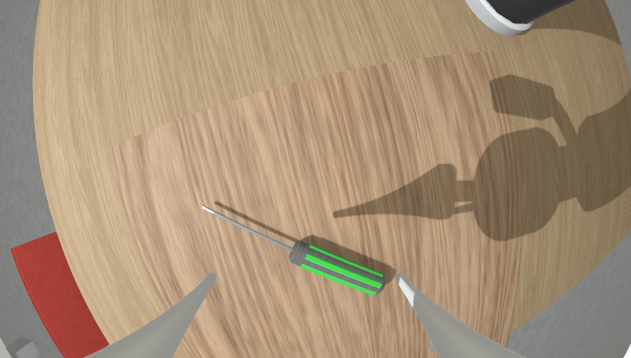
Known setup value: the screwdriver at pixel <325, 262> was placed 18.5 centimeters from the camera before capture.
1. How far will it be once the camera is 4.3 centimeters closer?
Going by the figure you gave, it's 14.2 centimeters.
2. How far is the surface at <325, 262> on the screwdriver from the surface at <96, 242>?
As the crow flies, the surface at <325, 262> on the screwdriver to the surface at <96, 242> is 23.6 centimeters.
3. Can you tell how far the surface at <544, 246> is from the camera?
The surface at <544, 246> sits 21.2 centimeters from the camera.
